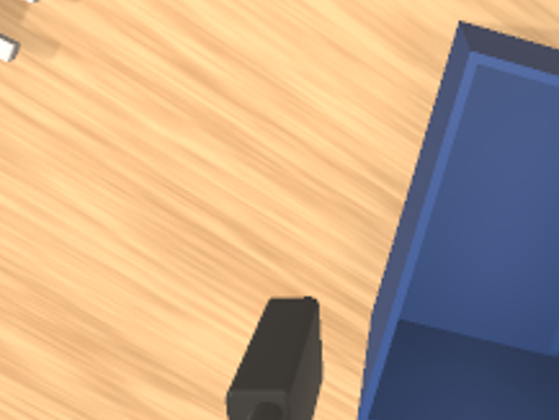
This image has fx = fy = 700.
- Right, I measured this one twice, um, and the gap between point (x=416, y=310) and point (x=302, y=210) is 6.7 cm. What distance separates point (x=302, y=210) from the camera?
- 30.7 cm
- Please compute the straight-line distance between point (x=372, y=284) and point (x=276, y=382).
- 19.9 cm
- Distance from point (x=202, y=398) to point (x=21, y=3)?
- 18.7 cm
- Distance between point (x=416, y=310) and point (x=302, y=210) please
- 6.7 cm
